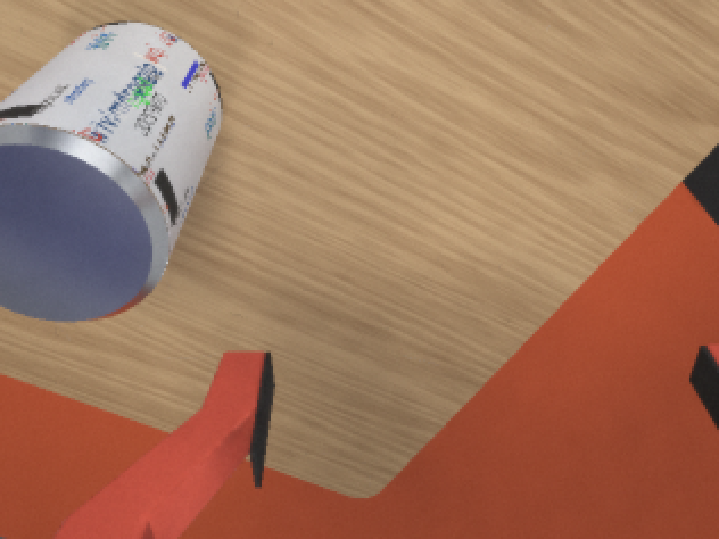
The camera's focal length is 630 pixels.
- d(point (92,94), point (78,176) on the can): 0.03 m.
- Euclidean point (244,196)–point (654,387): 0.27 m.
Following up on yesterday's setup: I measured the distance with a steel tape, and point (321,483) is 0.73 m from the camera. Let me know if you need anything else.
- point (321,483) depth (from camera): 0.73 m.
